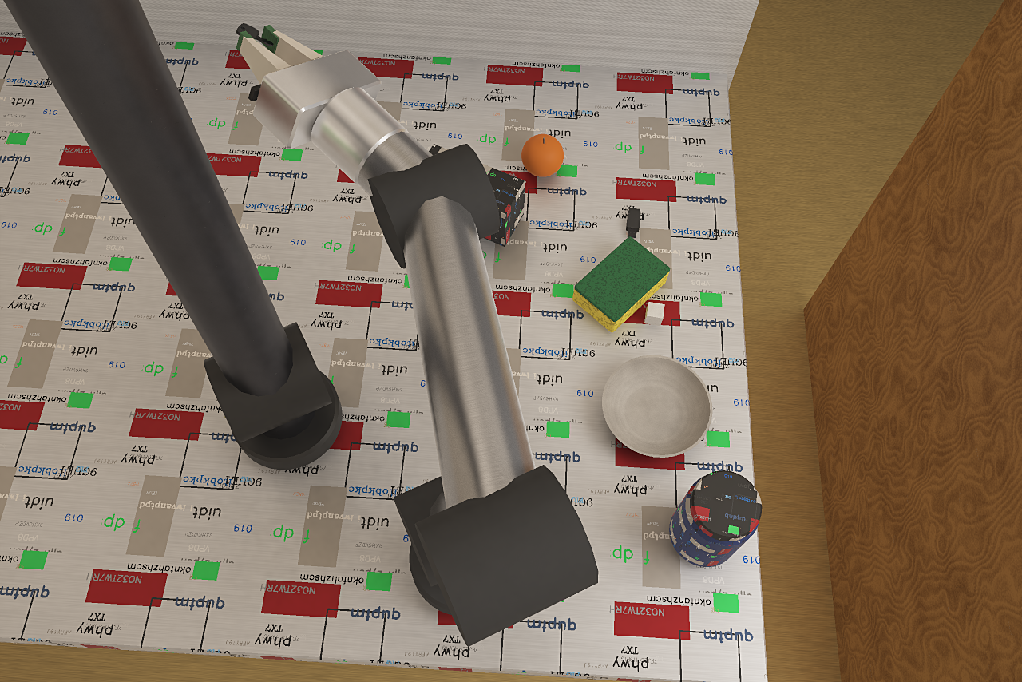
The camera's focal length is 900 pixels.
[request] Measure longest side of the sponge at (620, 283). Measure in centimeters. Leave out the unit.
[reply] 11.9
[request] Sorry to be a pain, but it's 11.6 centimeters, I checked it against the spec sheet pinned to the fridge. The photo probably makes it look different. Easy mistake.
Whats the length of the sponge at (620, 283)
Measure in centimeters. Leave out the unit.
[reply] 11.6
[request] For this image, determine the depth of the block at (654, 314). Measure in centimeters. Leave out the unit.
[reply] 115.1
